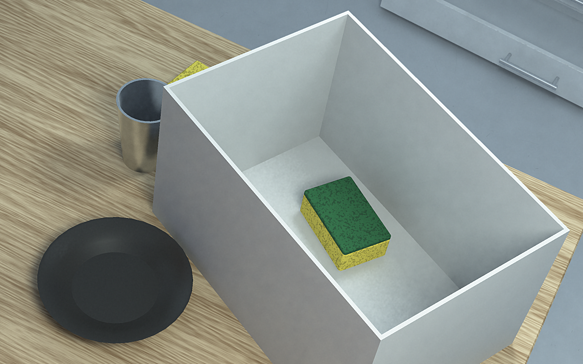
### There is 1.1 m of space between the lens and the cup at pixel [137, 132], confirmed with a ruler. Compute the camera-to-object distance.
1.1 m

